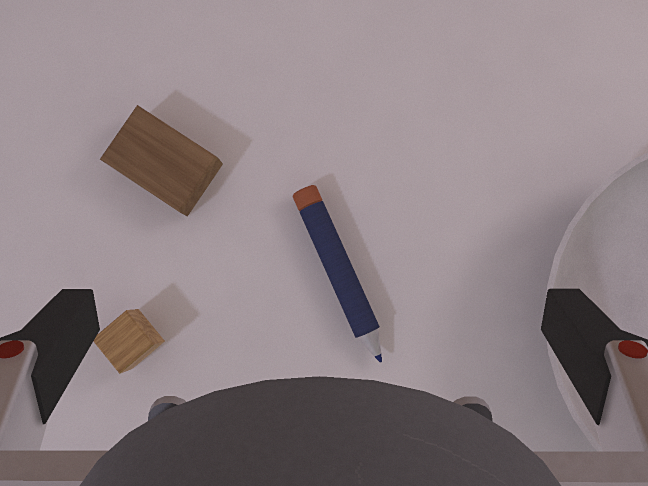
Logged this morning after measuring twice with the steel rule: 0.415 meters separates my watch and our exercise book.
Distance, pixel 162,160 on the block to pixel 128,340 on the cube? approx. 0.1 meters
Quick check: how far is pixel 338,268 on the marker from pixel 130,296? approx. 0.122 meters
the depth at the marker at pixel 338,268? approx. 0.343 meters
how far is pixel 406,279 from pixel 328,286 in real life approx. 0.045 meters
